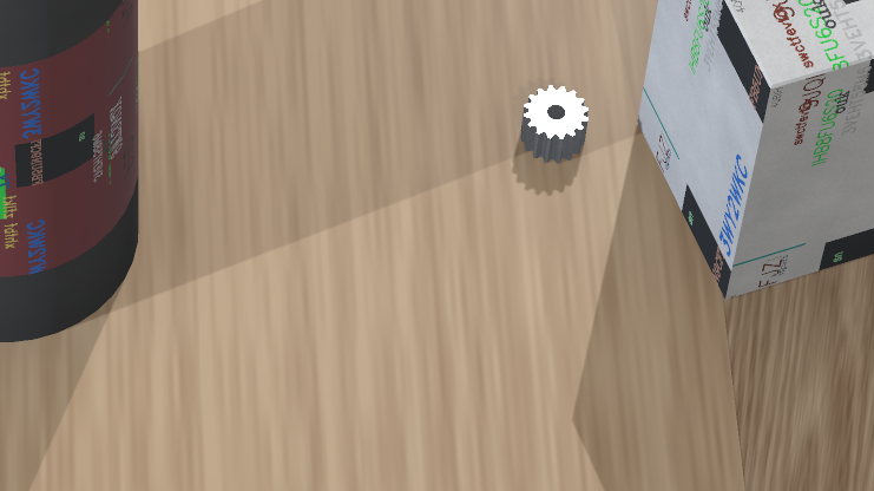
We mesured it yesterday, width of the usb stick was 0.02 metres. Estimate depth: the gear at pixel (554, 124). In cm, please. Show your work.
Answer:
Actual span ~ 2.1 cm
Opposite edges: (523, 120), (585, 128)
Span in the image = sqrt((585 - 523)**2 + (128 - 120)**2) = 63 px
Focal length ~ 4200 px
Depth = focal length * actual span / span in the image = 4200 * 2.1 / 63 = 140.0 cm
